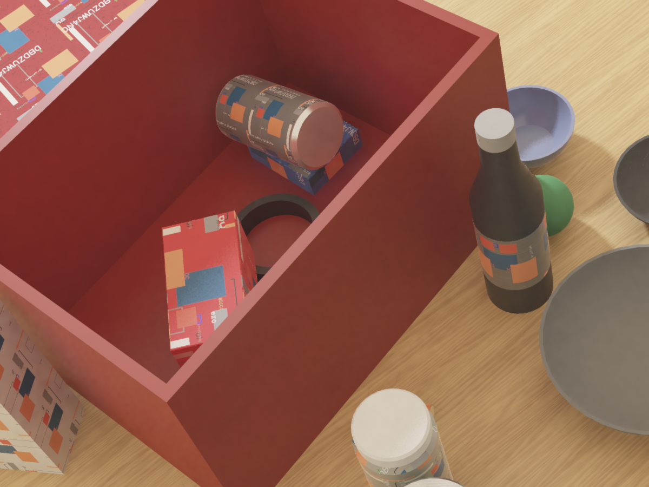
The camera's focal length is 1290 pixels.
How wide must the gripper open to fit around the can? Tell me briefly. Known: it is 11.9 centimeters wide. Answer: 11.9 centimeters
